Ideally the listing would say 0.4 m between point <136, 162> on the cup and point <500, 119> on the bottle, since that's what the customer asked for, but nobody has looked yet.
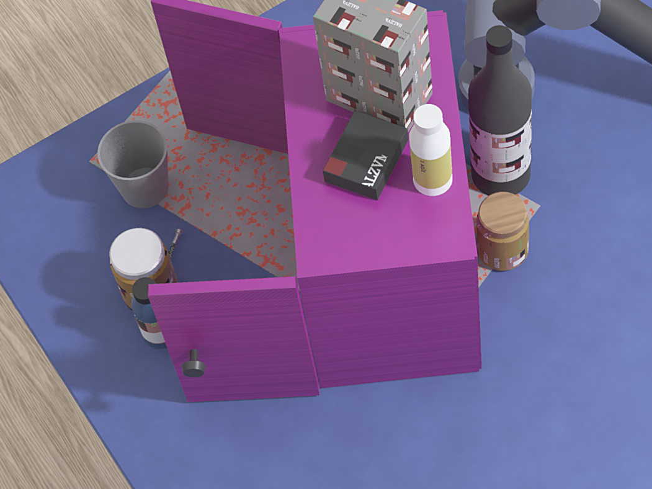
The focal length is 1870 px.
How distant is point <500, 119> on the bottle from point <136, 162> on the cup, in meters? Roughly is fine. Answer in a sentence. A straight line from point <136, 162> on the cup to point <500, 119> on the bottle would be 0.5 m long.
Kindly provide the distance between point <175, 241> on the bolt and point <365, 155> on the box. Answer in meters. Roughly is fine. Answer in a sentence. A straight line from point <175, 241> on the bolt to point <365, 155> on the box would be 0.4 m long.
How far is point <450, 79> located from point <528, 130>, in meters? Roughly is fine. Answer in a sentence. A string stretched from point <450, 79> to point <528, 130> would measure 0.2 m.
